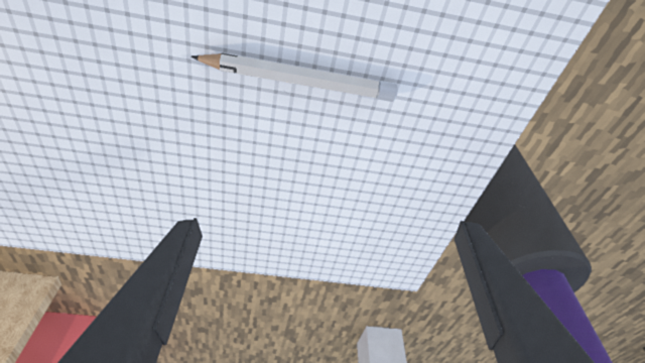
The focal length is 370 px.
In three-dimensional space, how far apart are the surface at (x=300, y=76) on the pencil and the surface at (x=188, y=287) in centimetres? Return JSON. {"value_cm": 177}
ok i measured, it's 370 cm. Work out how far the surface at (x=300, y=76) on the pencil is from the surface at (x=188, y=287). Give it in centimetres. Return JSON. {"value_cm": 370}
